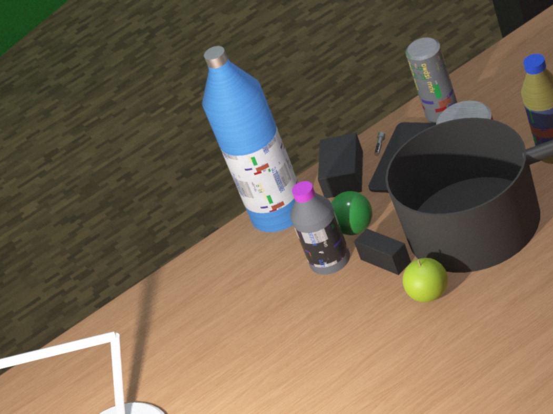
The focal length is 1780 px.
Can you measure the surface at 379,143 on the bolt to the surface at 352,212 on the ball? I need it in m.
0.2
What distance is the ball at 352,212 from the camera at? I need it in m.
2.55
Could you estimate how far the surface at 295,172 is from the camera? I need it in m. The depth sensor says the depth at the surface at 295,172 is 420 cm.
4.2
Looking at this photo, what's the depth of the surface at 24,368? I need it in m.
2.58
